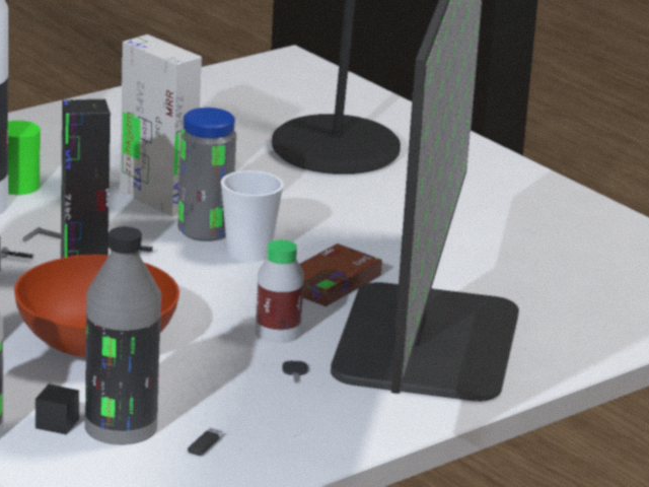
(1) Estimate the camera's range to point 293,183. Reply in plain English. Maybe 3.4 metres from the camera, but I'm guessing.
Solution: The depth is 2.82 metres.
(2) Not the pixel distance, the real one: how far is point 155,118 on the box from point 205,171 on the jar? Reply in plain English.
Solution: Approximately 0.11 metres.
